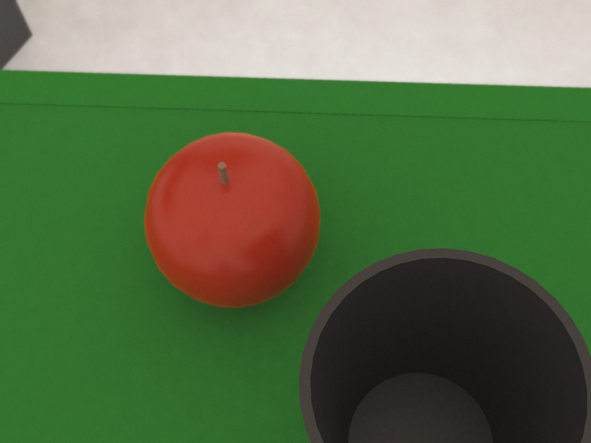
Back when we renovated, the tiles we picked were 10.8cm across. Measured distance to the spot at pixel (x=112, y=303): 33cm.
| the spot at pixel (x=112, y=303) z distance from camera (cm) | 33 |
